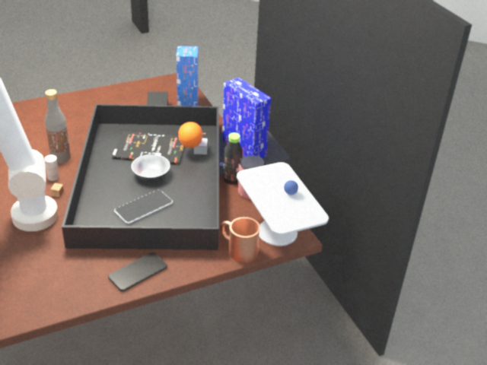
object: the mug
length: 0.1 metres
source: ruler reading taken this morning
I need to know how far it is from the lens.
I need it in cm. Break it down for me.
Actual size = 10.0 cm (from the question)
Opposite edges: (240, 217), (240, 261)
Apparent size = 261 − 217 = 44 px
Focal length ≈ 680 px
Depth = focal length × actual size / apparent size = 680 × 10.0 / 44 = 154.5 cm
